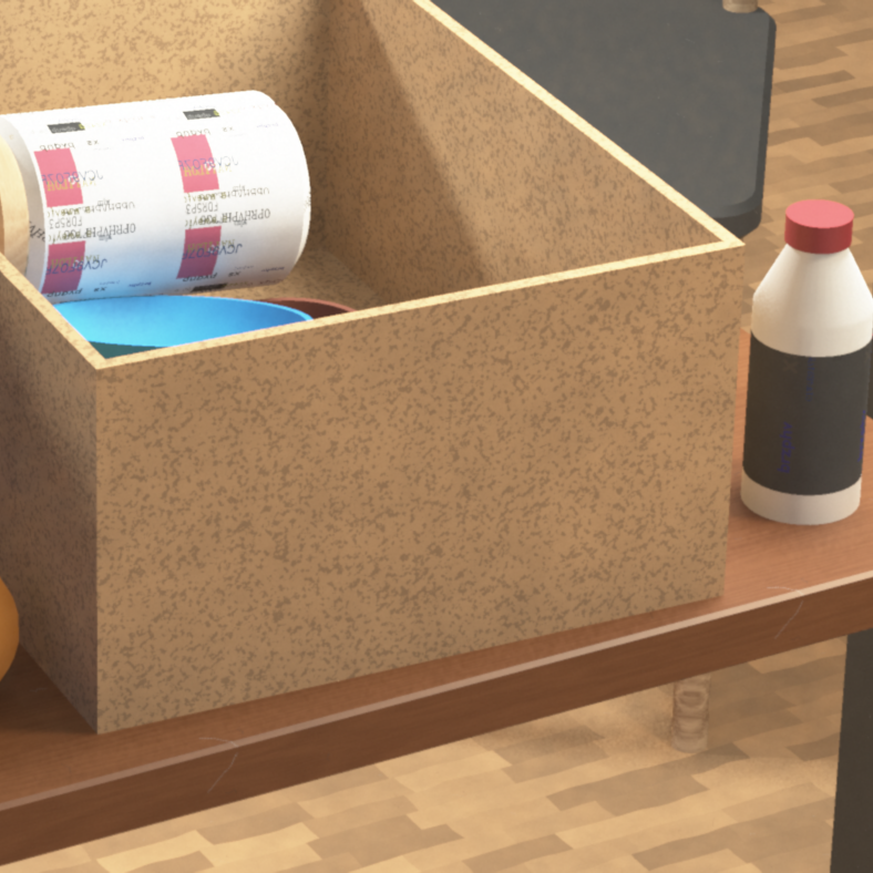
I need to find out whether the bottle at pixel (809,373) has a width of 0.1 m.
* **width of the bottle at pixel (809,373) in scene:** 0.05 m
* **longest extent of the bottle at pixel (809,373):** 0.15 m
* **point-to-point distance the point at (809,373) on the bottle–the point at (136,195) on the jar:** 0.31 m
